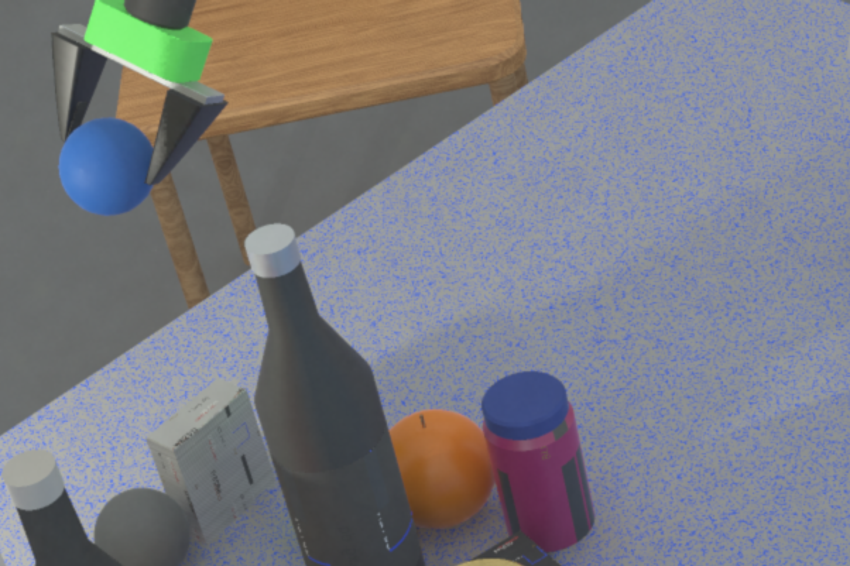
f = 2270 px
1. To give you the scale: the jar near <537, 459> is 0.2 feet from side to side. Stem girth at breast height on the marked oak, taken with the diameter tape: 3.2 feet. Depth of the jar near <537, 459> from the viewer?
approx. 5.1 feet
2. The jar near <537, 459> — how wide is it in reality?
0.2 feet
